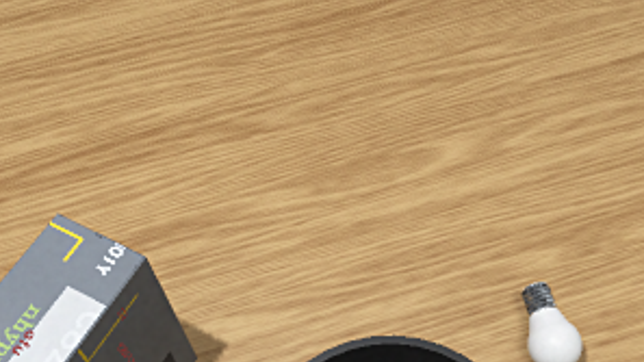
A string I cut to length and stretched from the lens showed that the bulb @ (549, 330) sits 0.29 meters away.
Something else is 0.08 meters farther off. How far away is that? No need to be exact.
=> 0.37 meters.
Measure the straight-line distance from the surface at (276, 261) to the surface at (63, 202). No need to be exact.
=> Roughly 0.09 meters.
